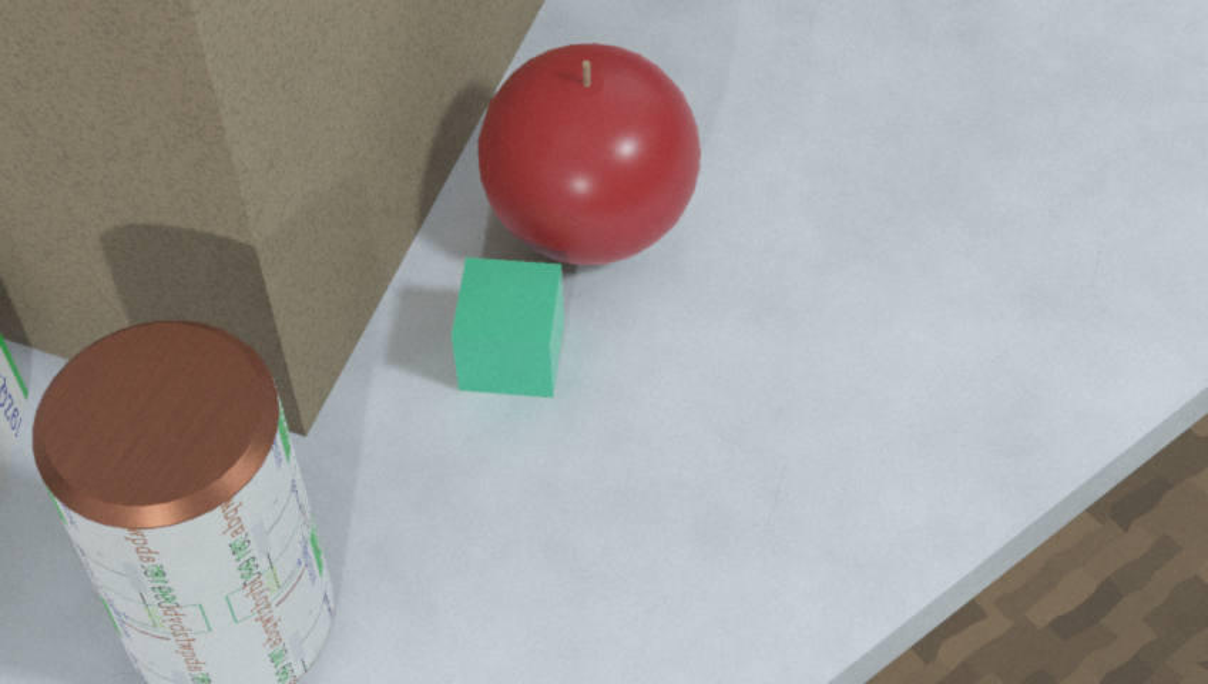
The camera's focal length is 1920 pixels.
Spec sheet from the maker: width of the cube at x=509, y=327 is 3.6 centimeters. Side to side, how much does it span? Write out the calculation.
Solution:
True size = 3.6 cm (your figure)
There's nothing to calculate: the width is 3.6 cm.
